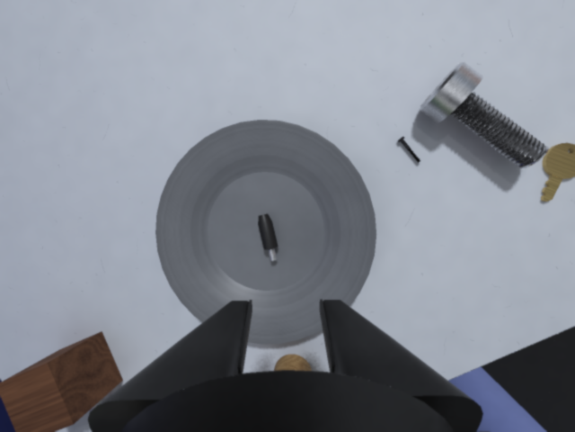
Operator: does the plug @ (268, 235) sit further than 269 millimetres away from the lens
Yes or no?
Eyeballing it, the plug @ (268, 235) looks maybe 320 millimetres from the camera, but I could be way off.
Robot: No.
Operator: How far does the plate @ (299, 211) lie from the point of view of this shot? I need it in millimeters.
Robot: 221 millimetres.
